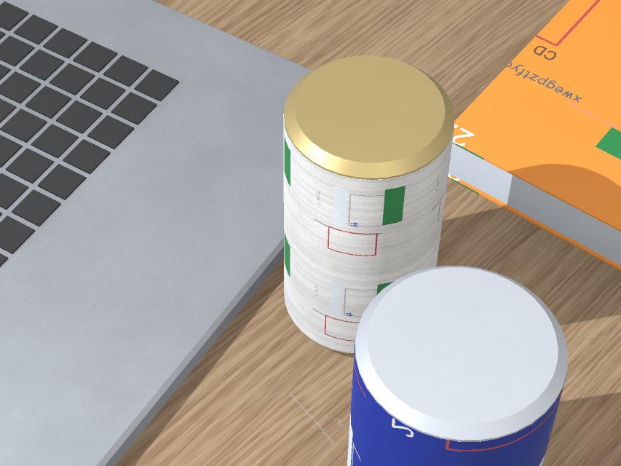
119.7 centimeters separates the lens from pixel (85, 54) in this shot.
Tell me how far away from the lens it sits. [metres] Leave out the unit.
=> 1.197
